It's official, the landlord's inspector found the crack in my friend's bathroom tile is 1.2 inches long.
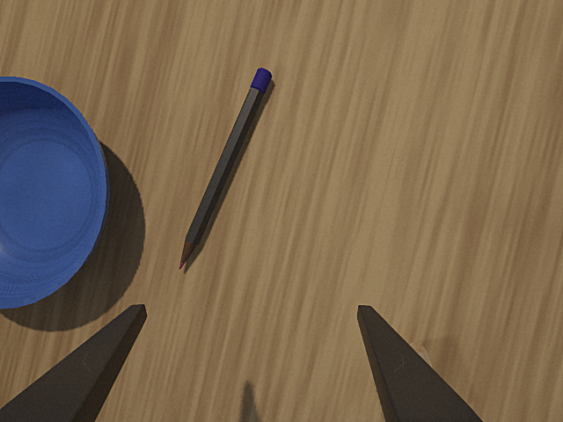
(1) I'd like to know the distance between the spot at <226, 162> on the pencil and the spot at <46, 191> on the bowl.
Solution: 4.9 inches
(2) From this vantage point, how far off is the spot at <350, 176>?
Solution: 7.1 inches
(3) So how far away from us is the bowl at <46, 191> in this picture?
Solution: 7.9 inches
